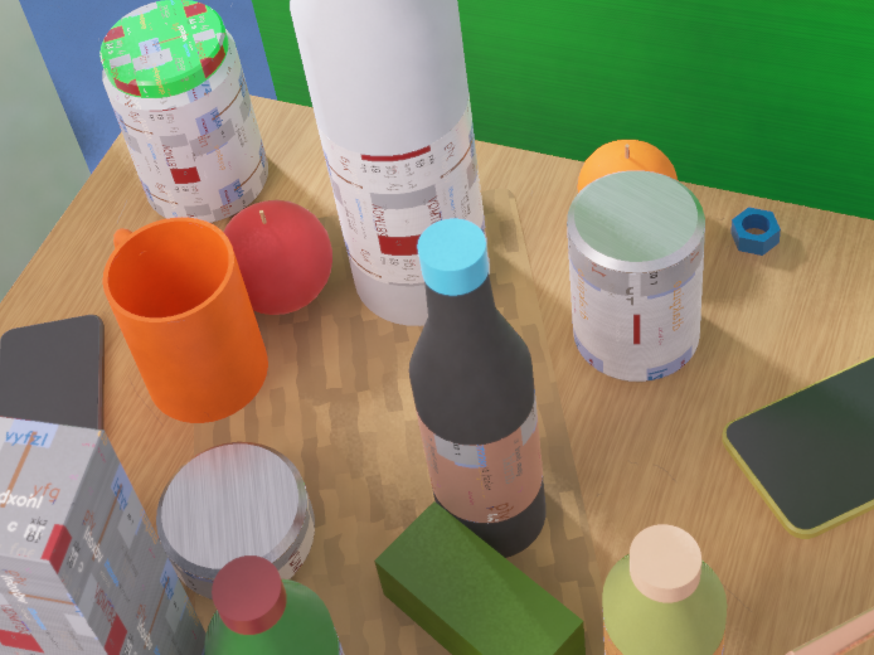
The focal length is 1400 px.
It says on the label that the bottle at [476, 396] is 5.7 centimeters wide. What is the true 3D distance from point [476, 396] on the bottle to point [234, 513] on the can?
I get 18.3 centimeters.
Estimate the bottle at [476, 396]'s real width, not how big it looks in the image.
5.7 centimeters wide.
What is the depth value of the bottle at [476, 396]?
The depth is 65.7 centimeters.
